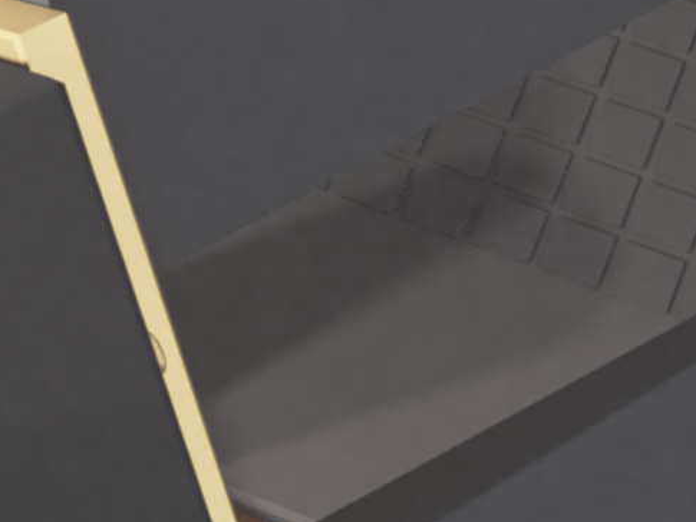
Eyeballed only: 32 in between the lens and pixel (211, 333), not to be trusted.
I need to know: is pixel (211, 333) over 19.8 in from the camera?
yes
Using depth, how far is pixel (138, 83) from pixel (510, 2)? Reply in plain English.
Pixel (138, 83) and pixel (510, 2) are 1.7 in apart.
